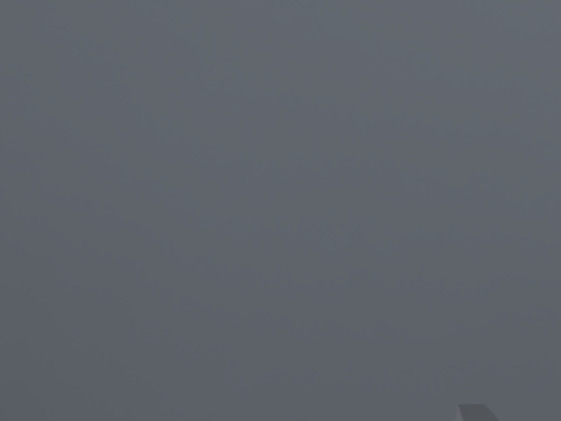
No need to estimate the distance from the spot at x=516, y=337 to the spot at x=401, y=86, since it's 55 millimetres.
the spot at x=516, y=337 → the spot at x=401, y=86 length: 55 millimetres
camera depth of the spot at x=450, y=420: 155 millimetres
